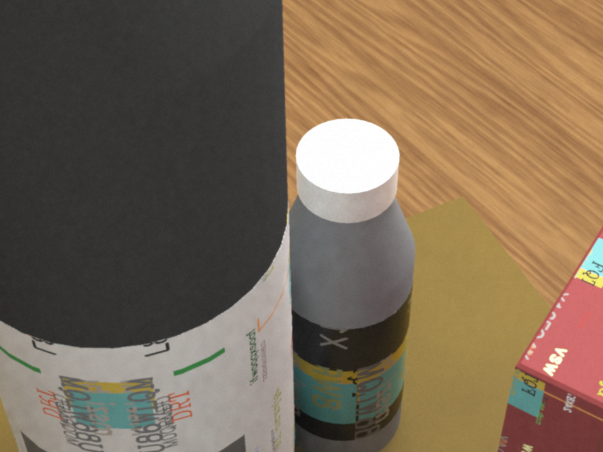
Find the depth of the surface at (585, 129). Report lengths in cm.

~141.7 centimetres

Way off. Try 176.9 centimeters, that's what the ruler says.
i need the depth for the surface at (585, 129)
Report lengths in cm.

176.9 centimetres

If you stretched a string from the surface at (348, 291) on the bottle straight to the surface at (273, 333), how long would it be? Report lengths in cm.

~6.2 centimetres

